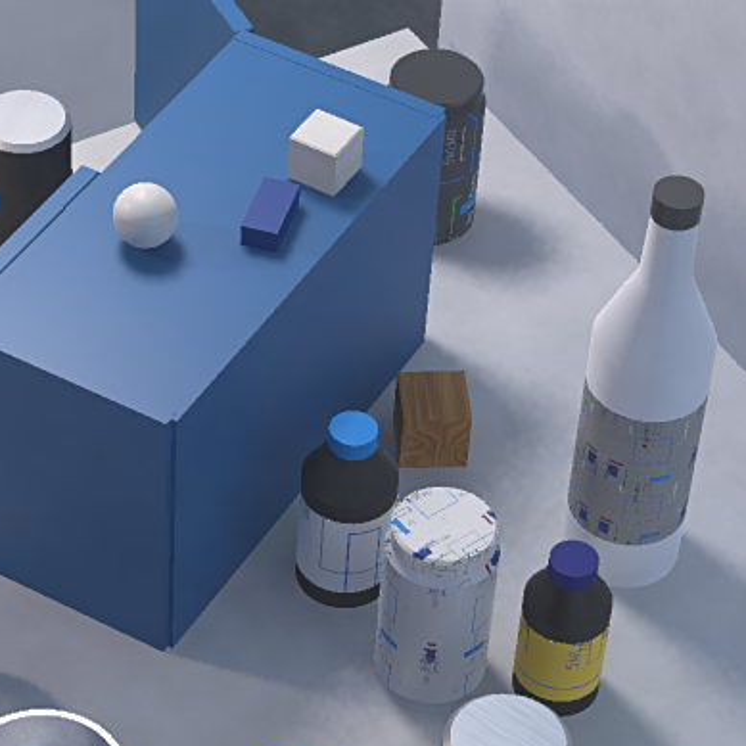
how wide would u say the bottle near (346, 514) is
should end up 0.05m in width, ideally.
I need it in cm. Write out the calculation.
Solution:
Distance from the camera ≈ 192.9 cm
Edge pixels: (300, 505), (392, 513)
Apparent size = √((392 − 300)² + (513 − 505)²) = 92 px
Focal length ≈ 3110 px
True size = distance from the camera × apparent size / focal length = 192.9 × 92 / 3110 = 5.7 cm
